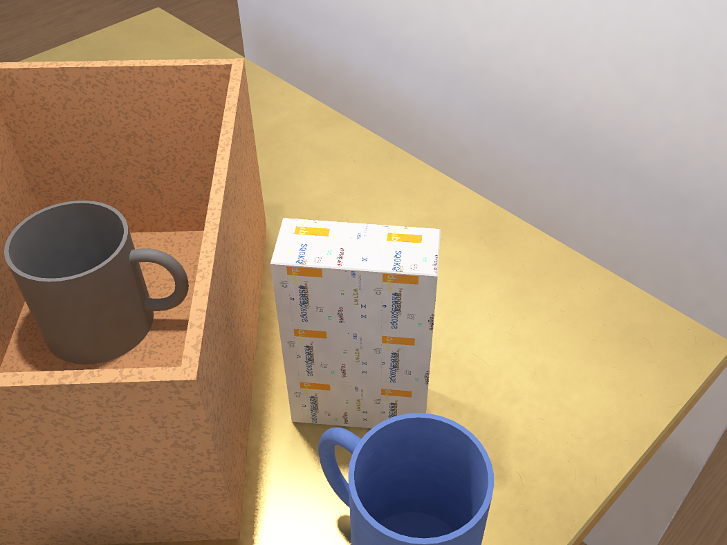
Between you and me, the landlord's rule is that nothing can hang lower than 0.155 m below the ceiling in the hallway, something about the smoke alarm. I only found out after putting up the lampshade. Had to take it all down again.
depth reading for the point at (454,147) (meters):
0.926
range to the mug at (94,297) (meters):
0.547
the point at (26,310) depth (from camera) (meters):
0.631
